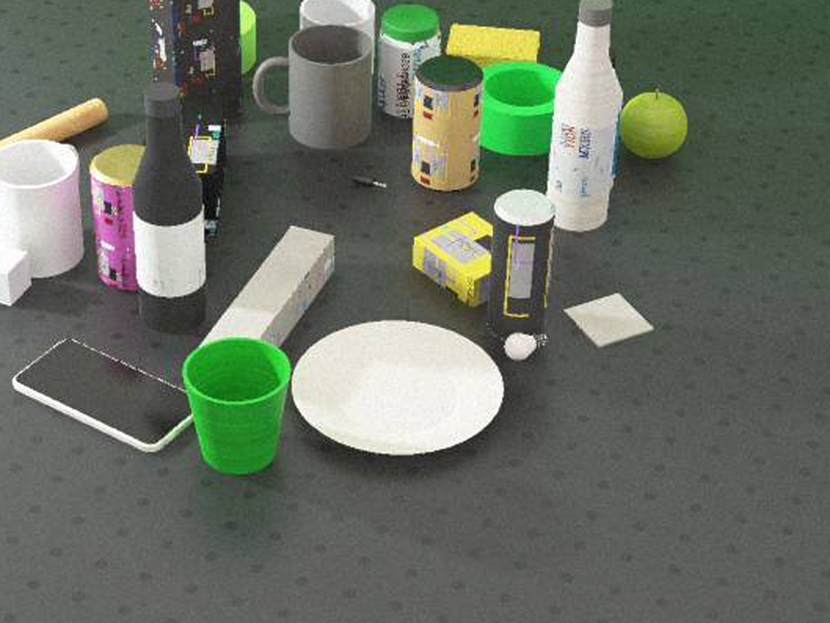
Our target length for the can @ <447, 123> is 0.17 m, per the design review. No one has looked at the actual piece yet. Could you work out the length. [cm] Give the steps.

Depth ≈ 193.9 cm
Edges: (445, 192), (450, 55)
Apparent size = √((450 − 445)² + (192 − 55)²) = 137 px
Focal length ≈ 1990 px
Physical size = depth × apparent size / focal length = 193.9 × 137 / 1990 = 13.3 cm
